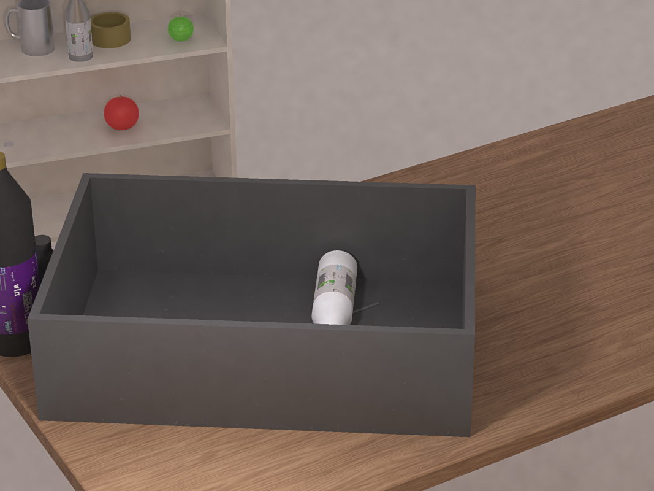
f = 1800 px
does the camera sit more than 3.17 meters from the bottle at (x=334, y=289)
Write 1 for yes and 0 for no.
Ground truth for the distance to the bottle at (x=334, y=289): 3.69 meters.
1.

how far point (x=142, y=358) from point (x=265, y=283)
It comes to 0.55 meters.

